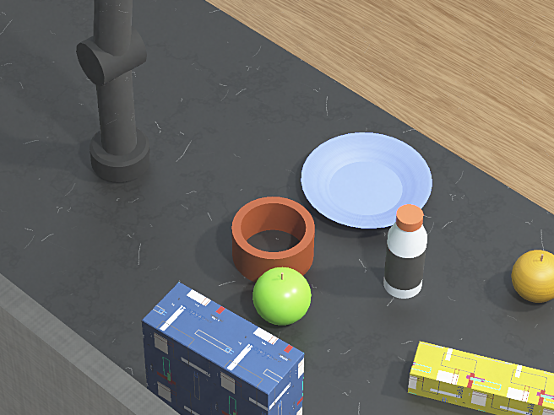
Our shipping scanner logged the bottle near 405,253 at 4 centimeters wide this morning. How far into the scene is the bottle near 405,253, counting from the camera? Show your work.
Physical size = 4.0 cm (your figure)
Endpoints: (387, 249), (424, 253)
Size in the image = √((424 − 387)² + (253 − 249)²) = 37 px
Focal length ≈ 1630 px
Distance from the camera = focal length × physical size / size in the image = 1630 × 4.0 / 37 = 176.2 cm
